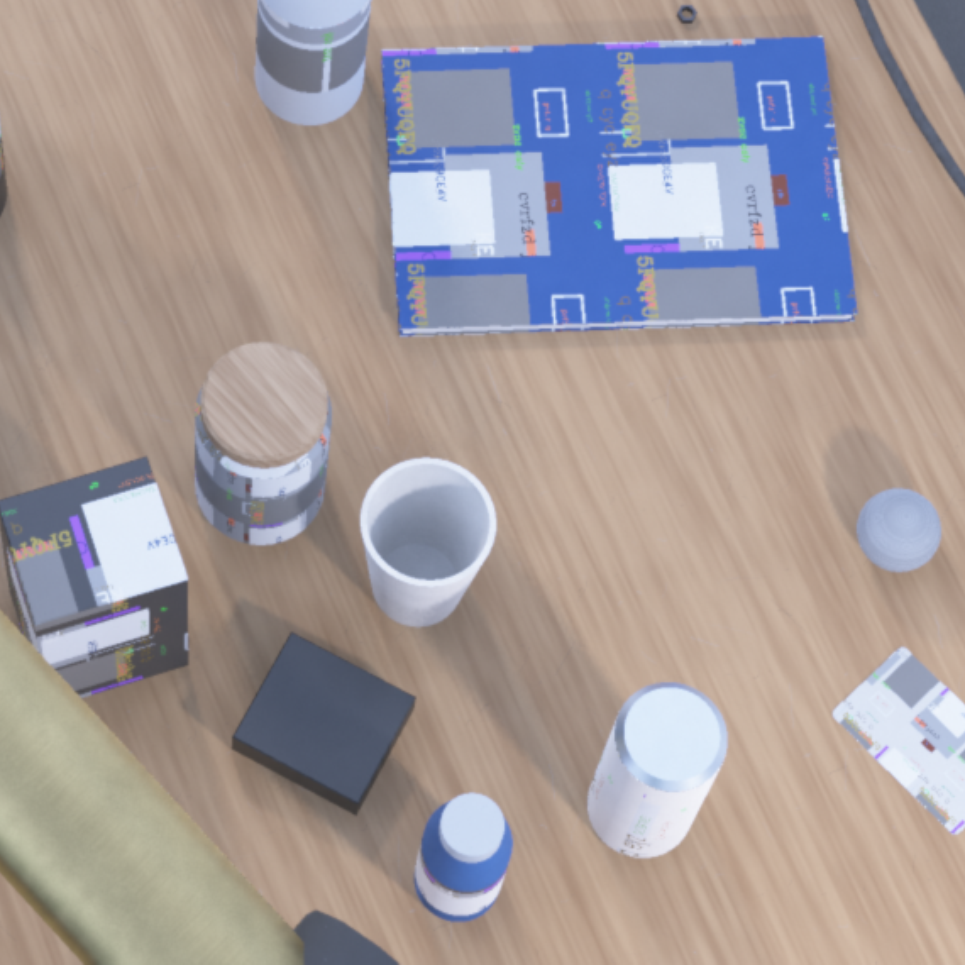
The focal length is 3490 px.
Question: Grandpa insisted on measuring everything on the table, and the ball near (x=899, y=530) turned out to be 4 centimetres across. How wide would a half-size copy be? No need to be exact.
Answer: 2 centimetres

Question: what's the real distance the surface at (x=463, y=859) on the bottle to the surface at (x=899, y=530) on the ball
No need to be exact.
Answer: 28 centimetres

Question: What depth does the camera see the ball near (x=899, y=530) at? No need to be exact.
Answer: 167 centimetres

